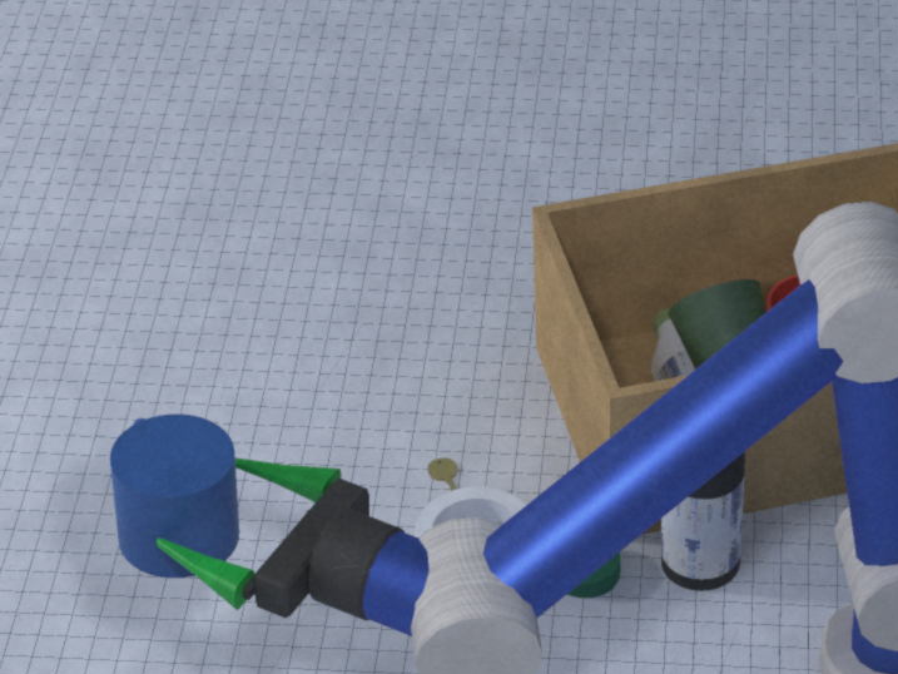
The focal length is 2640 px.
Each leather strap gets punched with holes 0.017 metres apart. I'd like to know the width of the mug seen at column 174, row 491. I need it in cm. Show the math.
Depth ≈ 191.9 cm
Edge pixels: (114, 501), (235, 491)
Apparent size = √((235 − 114)² + (501 − 491)²) = 121 px
Actual size = depth × apparent size / focal length = 191.9 × 121 / 2640 = 8.8 cm
